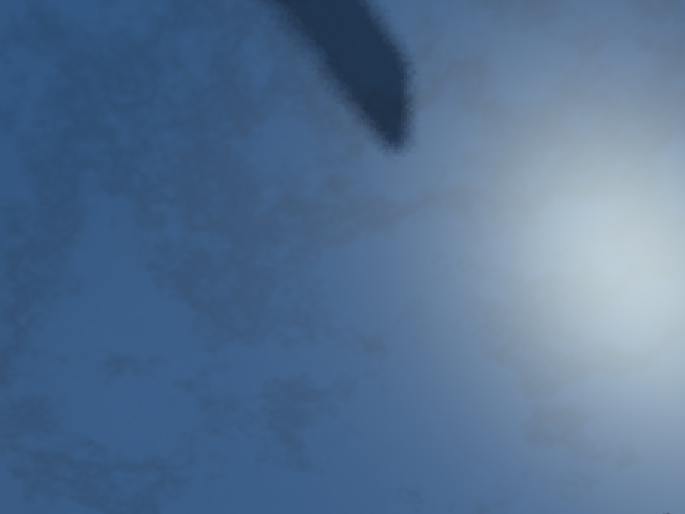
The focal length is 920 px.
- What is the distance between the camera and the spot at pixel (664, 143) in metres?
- 0.159 metres
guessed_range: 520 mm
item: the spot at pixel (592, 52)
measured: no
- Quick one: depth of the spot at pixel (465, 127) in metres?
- 0.154 metres
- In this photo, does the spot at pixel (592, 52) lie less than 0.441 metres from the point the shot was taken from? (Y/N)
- Y
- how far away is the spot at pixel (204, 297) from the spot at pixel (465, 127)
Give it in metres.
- 0.056 metres
